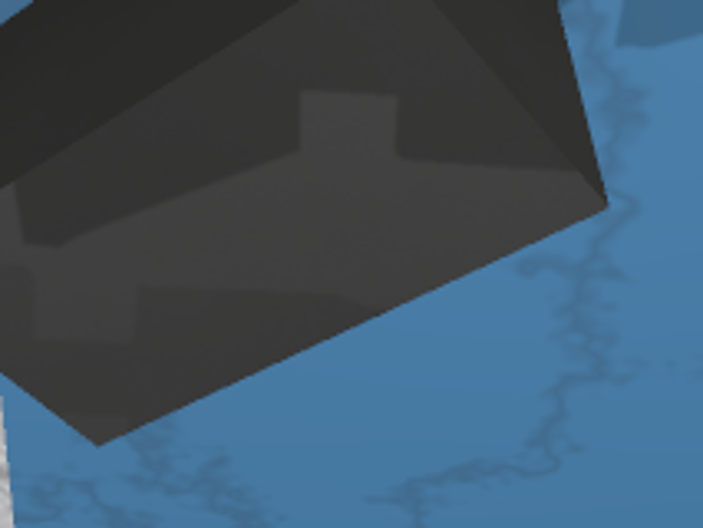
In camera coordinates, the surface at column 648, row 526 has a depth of 283 millimeters.
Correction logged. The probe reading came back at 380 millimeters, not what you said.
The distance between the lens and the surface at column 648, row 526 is 380 millimeters.
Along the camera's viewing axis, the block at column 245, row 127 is 201 millimeters out.
